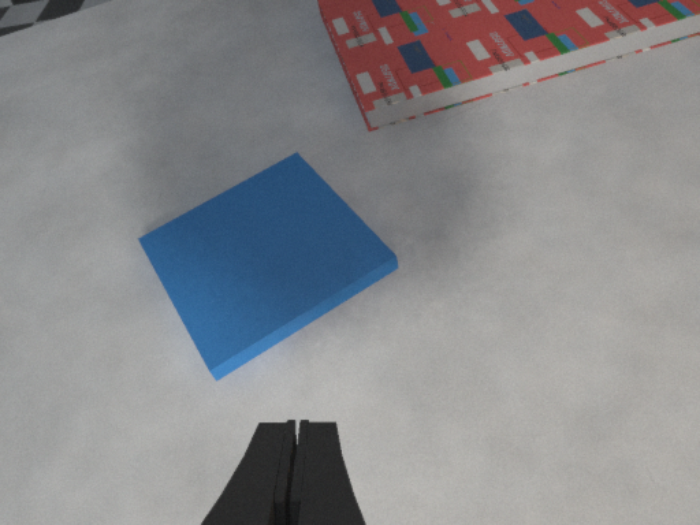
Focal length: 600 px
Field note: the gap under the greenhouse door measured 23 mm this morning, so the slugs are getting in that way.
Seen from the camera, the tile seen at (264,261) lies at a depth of 283 mm.
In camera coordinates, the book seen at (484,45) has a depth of 349 mm.
